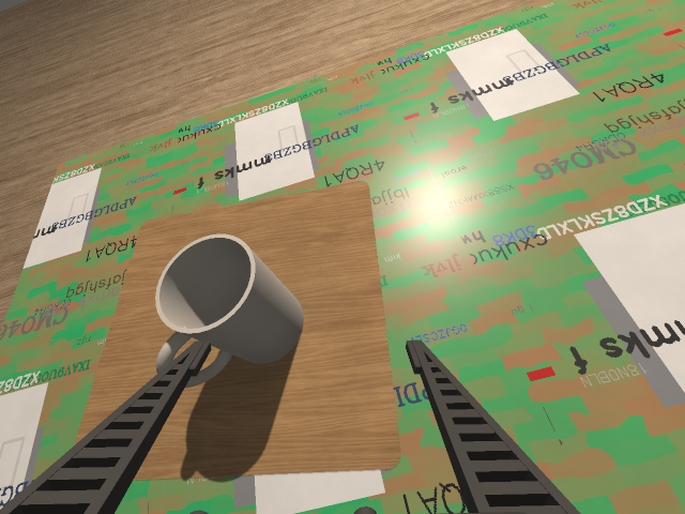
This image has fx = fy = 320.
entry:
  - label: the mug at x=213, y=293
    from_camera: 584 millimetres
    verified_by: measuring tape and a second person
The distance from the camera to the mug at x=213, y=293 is 584 millimetres.
